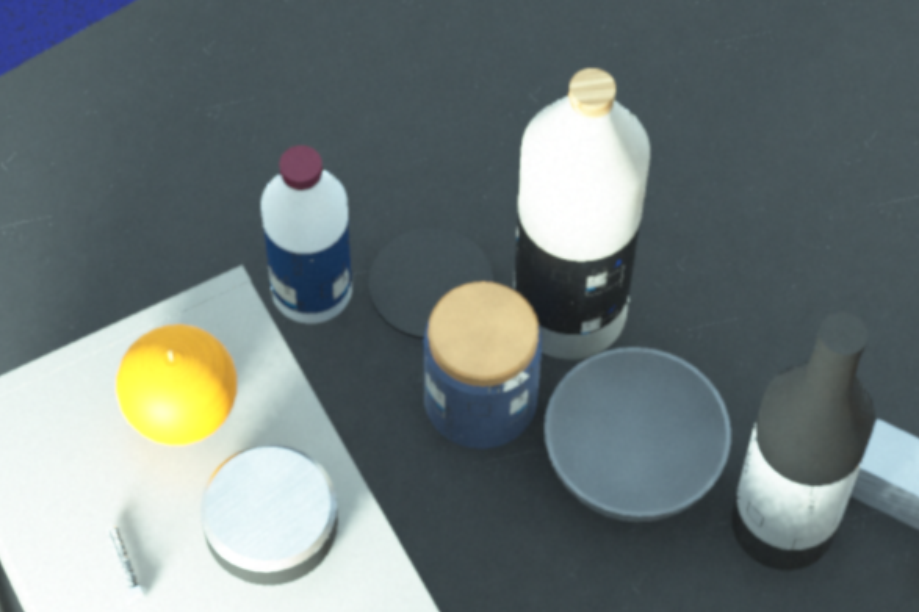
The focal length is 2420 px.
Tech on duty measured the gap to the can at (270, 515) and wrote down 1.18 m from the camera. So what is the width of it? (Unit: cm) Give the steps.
Distance from the camera ~ 118.0 cm (from the question)
Edges: (201, 515), (337, 515)
Span in the image = 337 - 201 = 136 px
Physical span = distance from the camera * span in the image / focal length = 118.0 * 136 / 2420 = 6.6 cm
